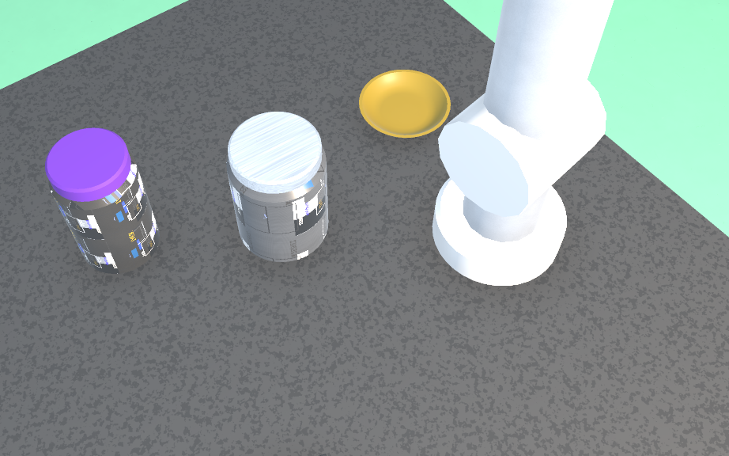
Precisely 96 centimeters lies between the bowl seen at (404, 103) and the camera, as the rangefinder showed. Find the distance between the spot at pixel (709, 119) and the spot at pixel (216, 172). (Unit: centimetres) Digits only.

150.9

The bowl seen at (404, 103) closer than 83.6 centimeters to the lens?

Nope

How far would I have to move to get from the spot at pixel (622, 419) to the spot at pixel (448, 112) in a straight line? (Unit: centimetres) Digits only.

37.7

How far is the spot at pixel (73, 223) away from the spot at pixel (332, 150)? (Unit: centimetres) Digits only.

30.5

